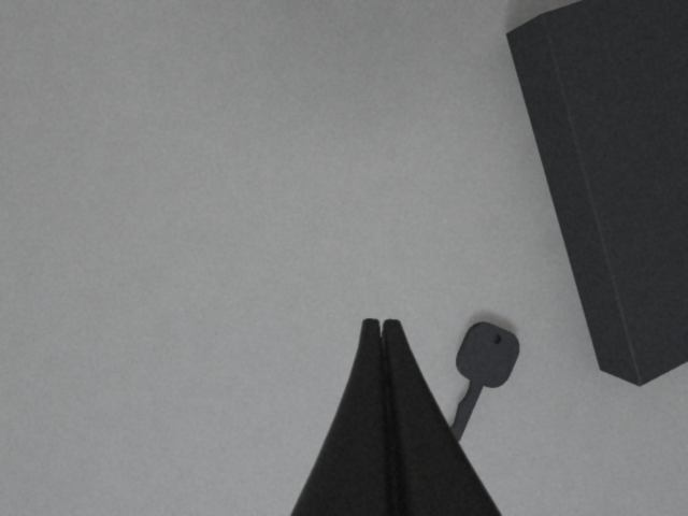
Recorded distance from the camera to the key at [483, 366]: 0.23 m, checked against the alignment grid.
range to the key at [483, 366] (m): 0.23
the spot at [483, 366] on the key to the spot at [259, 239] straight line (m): 0.111
